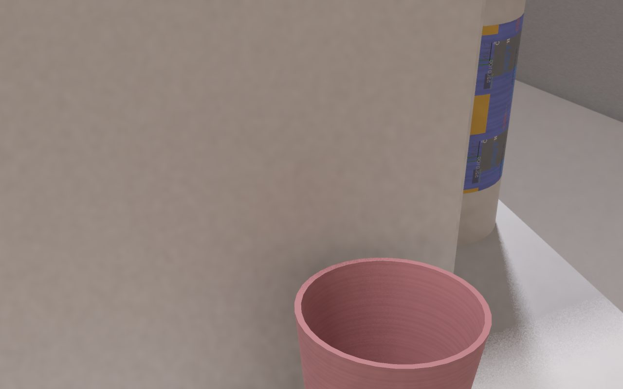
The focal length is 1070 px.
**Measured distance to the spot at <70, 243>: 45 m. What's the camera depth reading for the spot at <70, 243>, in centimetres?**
Roughly 45.2 centimeters. The 45 m figure must have the wrong number or unit.

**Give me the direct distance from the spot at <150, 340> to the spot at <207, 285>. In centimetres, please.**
3.7 centimeters

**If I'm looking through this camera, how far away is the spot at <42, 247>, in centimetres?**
44.5 centimeters

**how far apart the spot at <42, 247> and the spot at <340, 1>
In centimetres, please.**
16.7 centimeters

